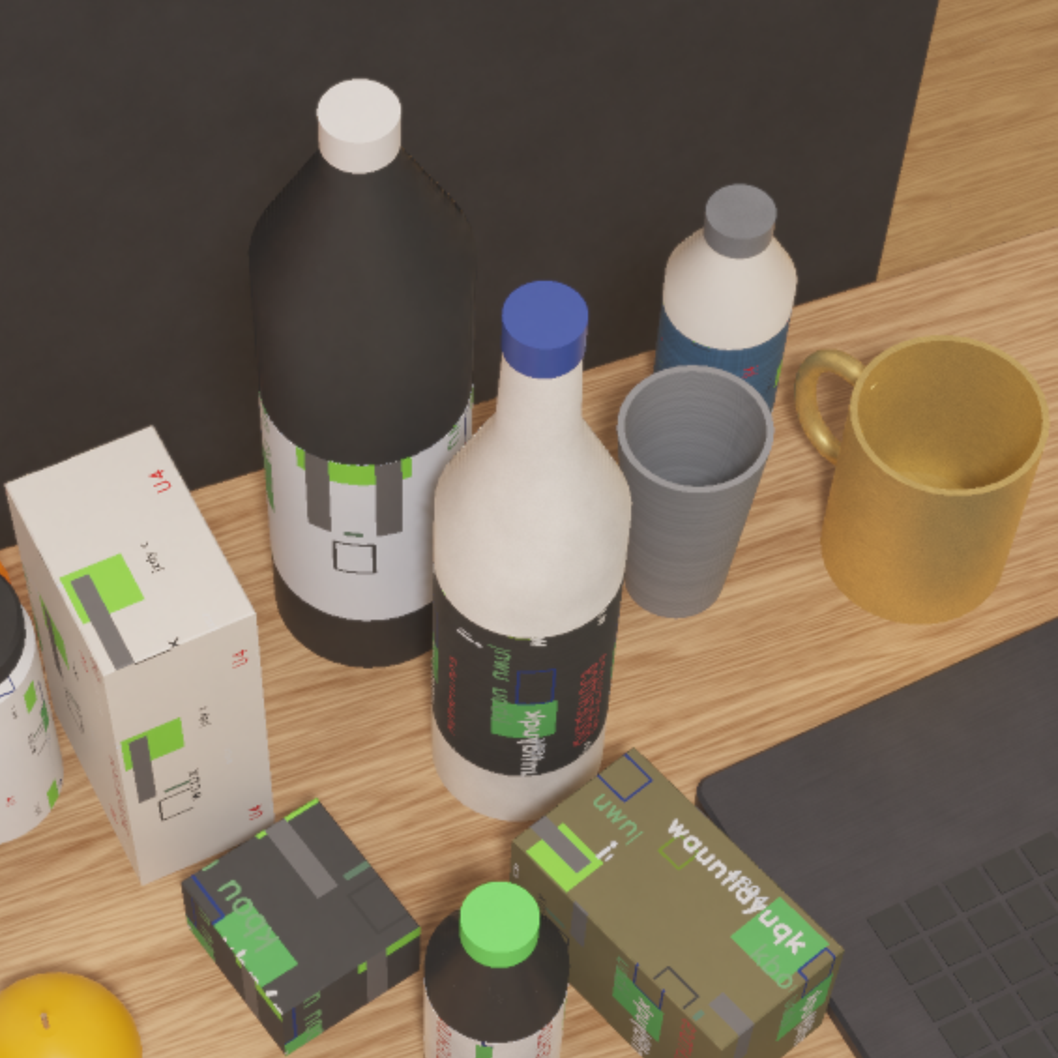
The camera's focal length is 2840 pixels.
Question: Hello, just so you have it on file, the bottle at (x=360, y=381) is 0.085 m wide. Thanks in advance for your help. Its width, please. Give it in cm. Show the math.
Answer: Real size = 8.5 cm (as stated)
No estimate is needed, so the answer is 8.5 cm.
